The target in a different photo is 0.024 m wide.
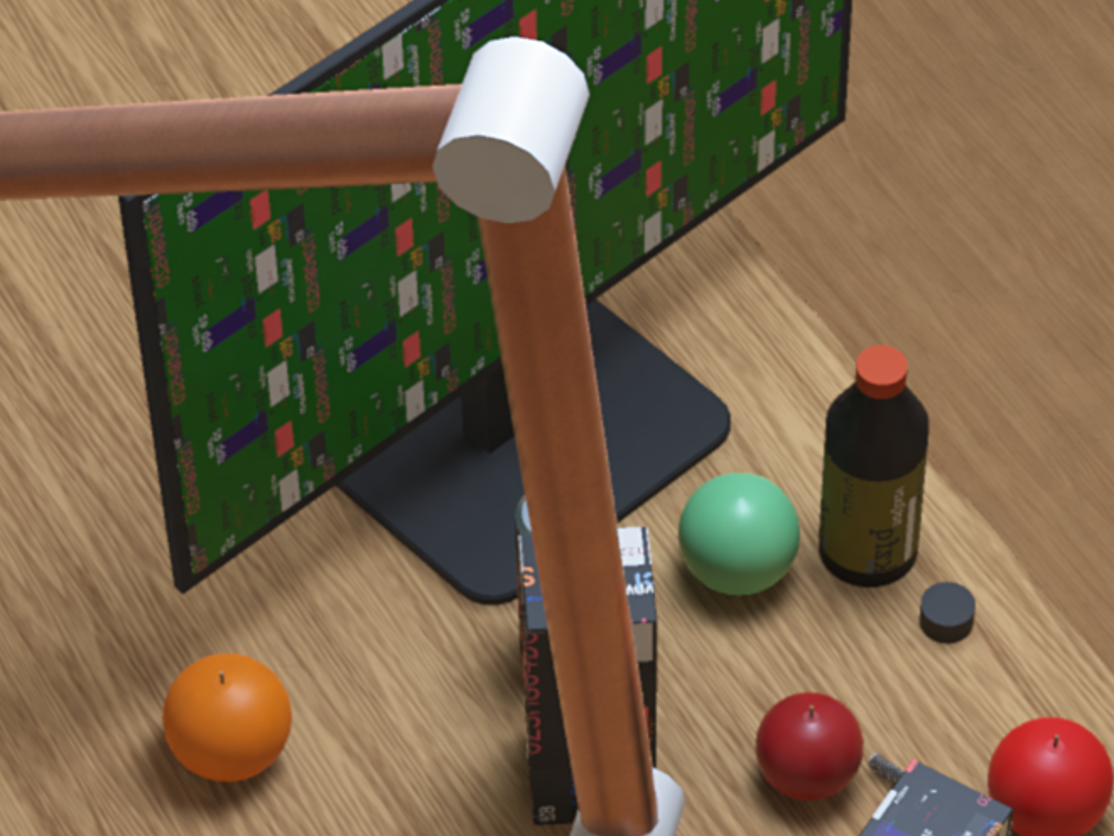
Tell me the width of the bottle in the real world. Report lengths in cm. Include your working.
Depth ~ 246.9 cm
Opposite edges: (824, 462), (923, 470)
Size in the image = sqrt((923 - 824)**2 + (470 - 462)**2) = 99 px
Focal length ~ 4150 px
Physical size = depth * size in the image / focal length = 246.9 * 99 / 4150 = 5.9 cm
